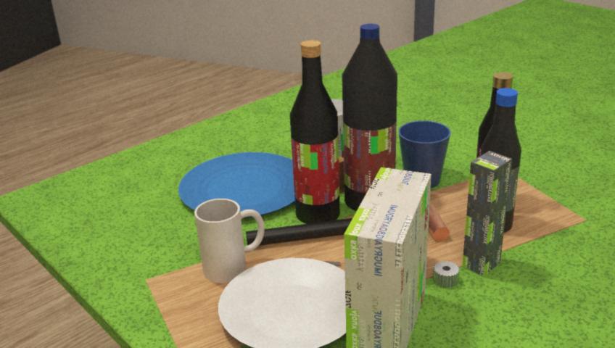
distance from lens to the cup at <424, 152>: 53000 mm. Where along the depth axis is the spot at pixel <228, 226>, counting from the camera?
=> 978 mm
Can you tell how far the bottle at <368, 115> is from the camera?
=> 1082 mm
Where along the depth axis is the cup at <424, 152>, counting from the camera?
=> 53000 mm can't be right. It looks like about 1186 mm.
